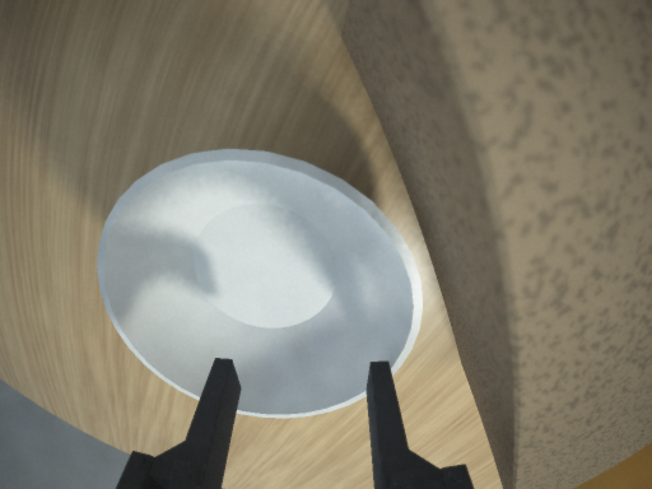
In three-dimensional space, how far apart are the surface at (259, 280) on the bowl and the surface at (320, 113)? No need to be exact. 0.07 m
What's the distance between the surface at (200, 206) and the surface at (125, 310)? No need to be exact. 0.05 m
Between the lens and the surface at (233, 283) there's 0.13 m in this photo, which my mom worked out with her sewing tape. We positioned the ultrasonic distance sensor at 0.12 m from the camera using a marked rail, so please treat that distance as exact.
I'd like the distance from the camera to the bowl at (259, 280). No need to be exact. 0.13 m
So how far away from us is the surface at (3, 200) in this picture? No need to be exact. 0.12 m
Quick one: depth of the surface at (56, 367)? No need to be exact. 0.18 m
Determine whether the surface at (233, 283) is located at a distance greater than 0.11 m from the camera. Yes
